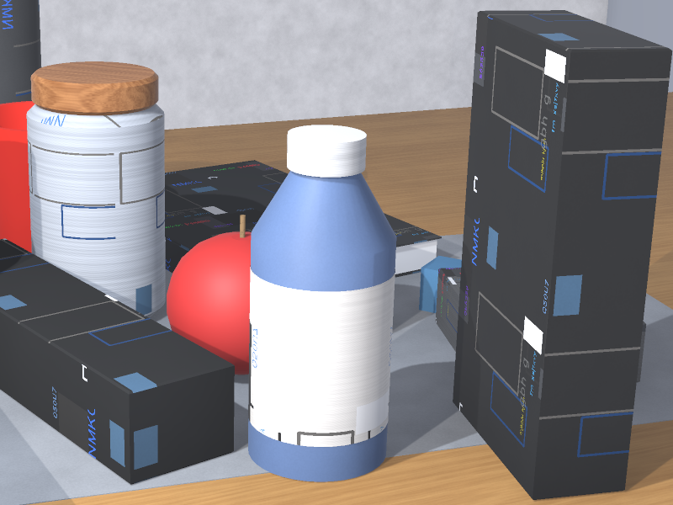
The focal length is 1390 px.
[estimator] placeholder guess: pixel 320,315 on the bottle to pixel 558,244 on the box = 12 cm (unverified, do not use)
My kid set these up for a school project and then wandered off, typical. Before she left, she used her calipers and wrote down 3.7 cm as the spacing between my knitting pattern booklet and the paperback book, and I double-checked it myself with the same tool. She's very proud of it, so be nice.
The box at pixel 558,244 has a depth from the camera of 49.9 cm.
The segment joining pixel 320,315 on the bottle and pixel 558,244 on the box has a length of 9.2 cm.
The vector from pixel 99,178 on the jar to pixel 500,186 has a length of 20.6 cm.
